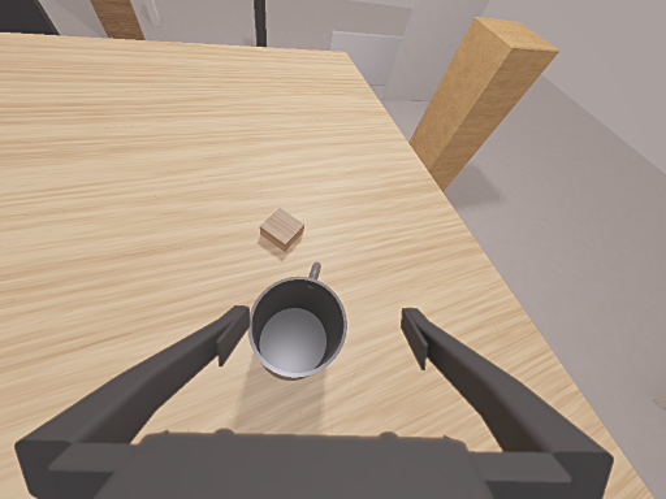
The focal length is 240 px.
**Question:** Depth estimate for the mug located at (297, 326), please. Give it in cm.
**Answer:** That's 29.9 cm.

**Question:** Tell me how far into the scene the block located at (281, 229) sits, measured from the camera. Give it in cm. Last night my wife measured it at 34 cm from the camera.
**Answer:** 34 cm.

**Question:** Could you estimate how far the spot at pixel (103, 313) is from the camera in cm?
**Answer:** It's 27 cm away.

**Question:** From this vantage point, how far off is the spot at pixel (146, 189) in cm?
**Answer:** The camera is 35.7 cm from the spot at pixel (146, 189).

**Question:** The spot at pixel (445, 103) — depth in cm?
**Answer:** The depth is 123.6 cm.

